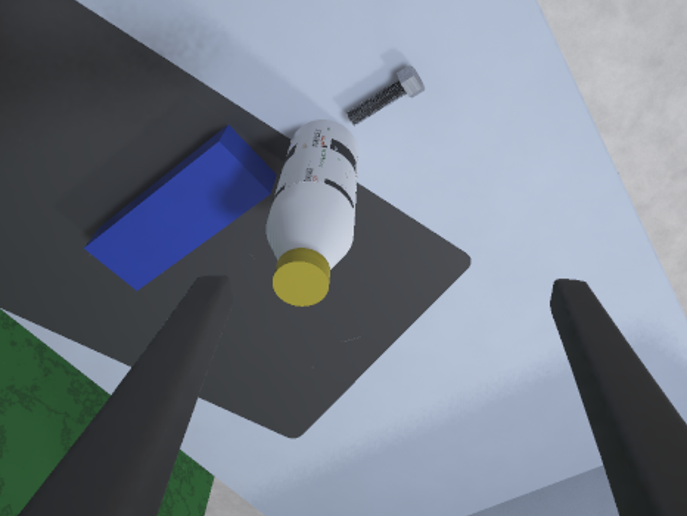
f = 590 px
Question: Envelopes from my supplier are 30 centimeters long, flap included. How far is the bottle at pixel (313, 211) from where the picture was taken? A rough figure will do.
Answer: approximately 34 centimeters

